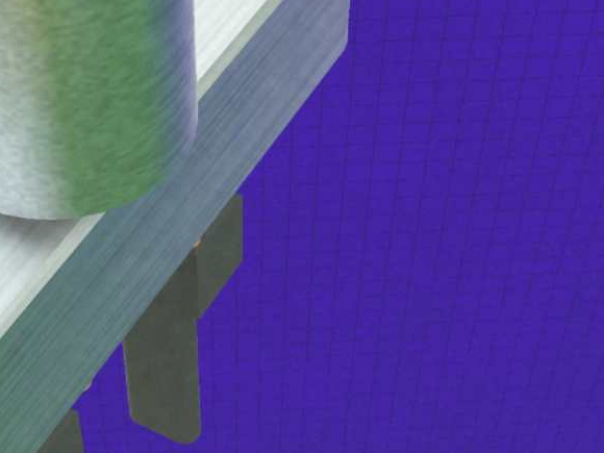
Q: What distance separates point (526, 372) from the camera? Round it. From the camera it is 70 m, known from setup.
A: That 70 m doesn't fit this picture. I'd estimate 70 cm.
